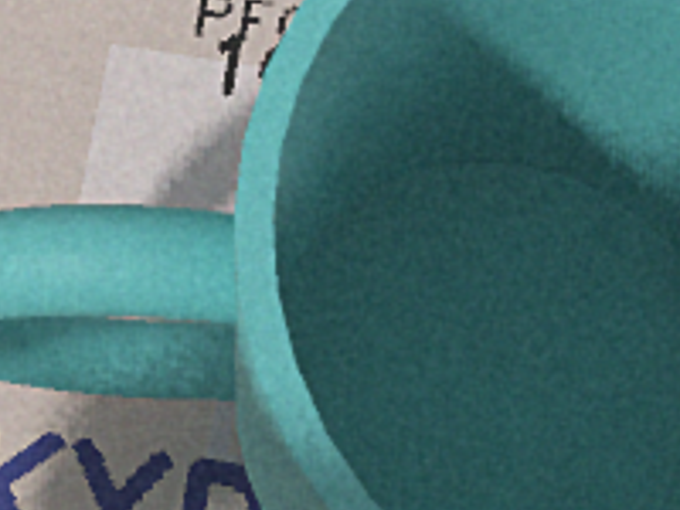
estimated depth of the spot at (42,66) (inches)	8.4
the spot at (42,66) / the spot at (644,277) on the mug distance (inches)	3.6
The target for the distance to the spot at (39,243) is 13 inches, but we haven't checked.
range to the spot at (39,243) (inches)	4.9
